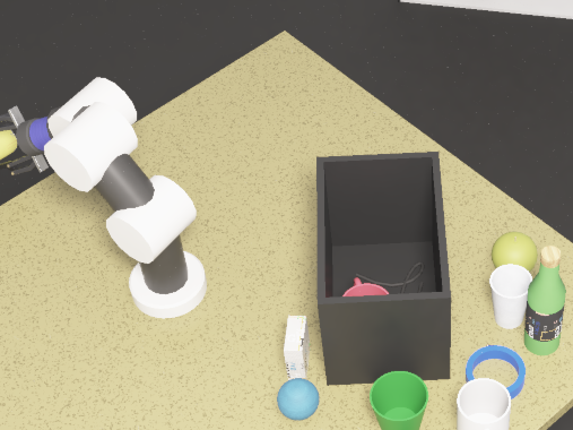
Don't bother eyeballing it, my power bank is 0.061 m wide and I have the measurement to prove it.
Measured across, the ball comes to 0.06 m.
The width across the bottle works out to 0.06 m.
